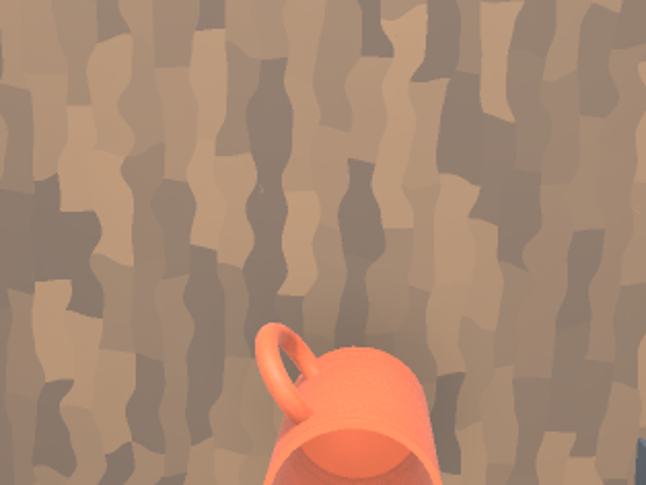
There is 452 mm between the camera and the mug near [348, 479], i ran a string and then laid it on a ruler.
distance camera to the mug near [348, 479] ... 452 mm
